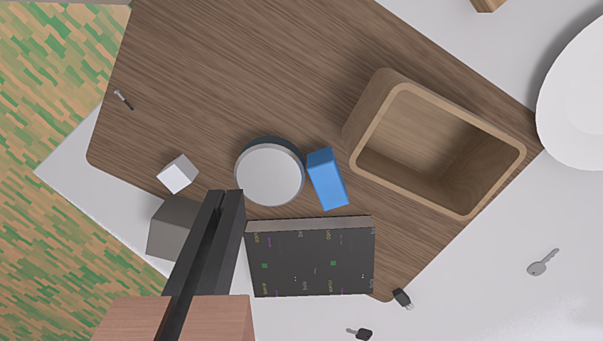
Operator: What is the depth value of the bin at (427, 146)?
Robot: Around 39.7 cm.
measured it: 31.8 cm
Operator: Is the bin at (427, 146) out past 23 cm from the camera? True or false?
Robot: True.
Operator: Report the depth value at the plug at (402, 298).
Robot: Around 39.7 cm.
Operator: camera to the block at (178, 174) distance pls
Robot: Around 31.3 cm.
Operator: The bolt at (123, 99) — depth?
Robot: Around 30.2 cm.
